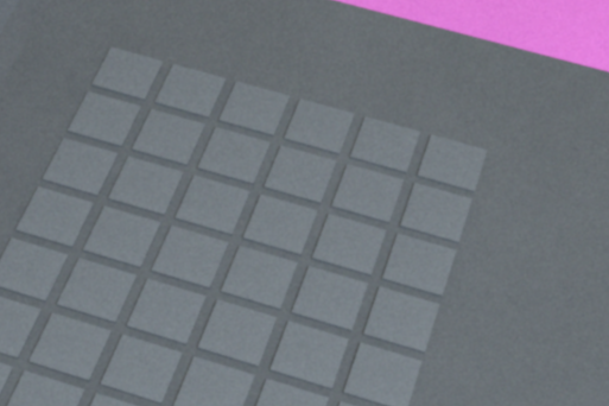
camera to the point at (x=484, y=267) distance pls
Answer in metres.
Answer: ~0.475 meters.
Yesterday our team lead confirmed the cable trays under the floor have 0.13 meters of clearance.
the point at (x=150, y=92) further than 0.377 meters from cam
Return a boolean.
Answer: True
